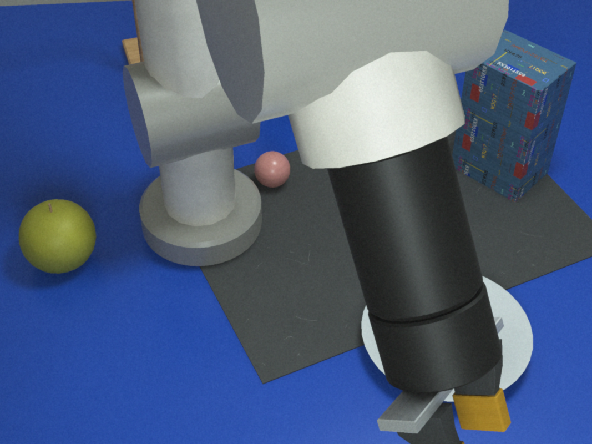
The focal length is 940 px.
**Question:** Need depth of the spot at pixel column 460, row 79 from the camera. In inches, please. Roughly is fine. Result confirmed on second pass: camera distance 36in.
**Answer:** 36in

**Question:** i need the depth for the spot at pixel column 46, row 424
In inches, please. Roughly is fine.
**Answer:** 25in

